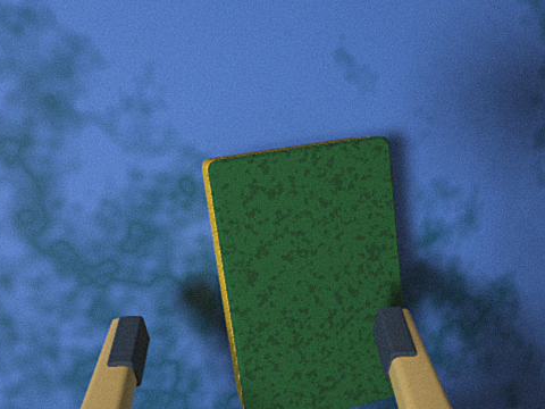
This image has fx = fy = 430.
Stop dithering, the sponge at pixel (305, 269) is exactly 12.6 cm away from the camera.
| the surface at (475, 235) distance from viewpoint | 16.8 cm |
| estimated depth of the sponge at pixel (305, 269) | 12.6 cm |
